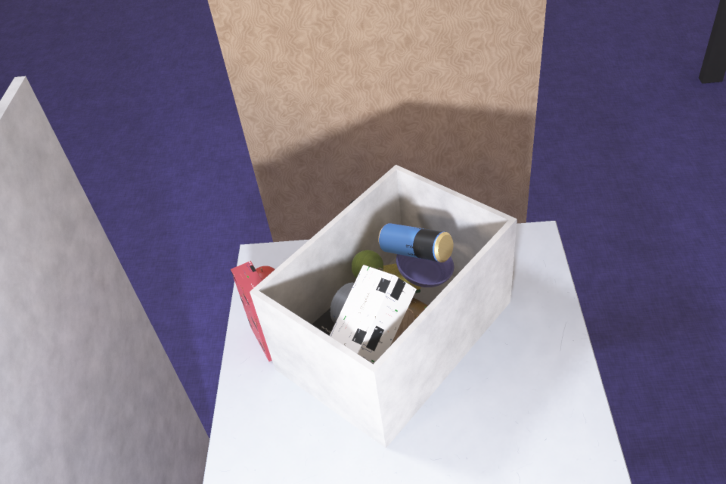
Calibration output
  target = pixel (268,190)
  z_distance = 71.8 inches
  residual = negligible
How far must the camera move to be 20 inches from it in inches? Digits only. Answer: 51.8
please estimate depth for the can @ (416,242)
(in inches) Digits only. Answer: 48.1
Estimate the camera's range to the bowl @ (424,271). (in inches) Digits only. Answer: 51.6
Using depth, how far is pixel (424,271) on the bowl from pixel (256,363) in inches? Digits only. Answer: 13.9
